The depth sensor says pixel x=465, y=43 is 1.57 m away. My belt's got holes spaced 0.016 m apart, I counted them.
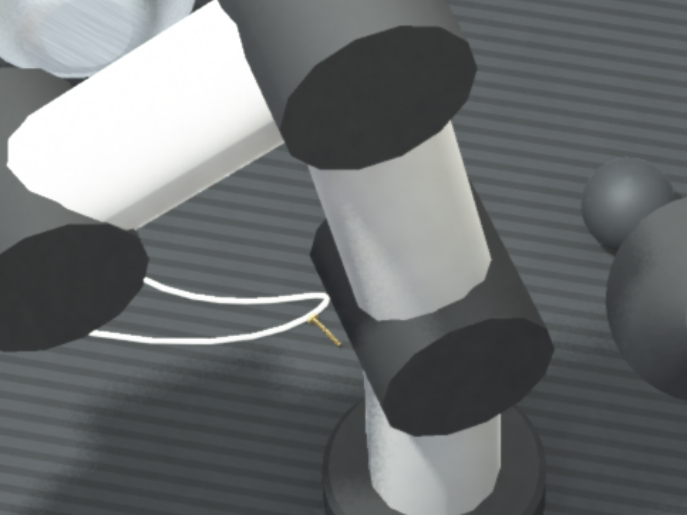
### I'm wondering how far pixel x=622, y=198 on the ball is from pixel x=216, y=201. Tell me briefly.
Straight line: 0.25 m.

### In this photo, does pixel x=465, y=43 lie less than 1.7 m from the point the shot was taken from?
yes

